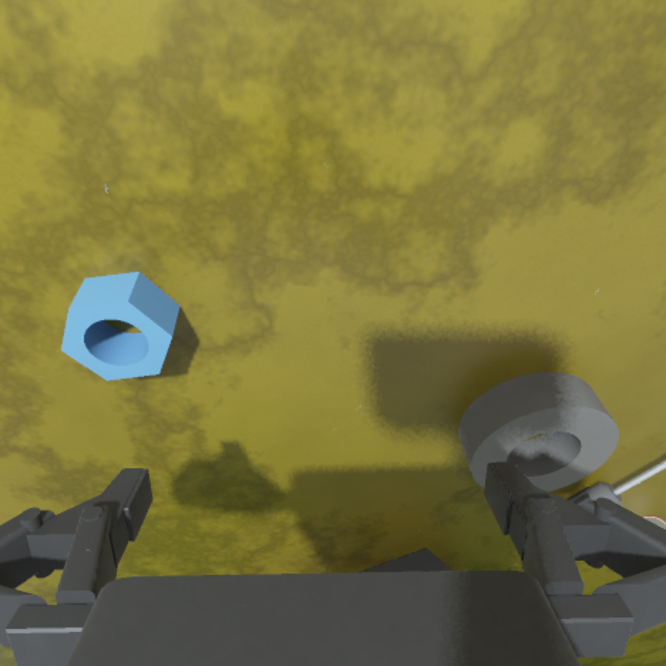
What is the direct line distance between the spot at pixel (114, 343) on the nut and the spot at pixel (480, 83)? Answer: ~6 inches
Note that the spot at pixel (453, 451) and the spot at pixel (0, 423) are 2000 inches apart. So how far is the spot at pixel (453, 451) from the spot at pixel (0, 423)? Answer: That 2000 inches doesn't fit this picture. I'd estimate 8 inches.
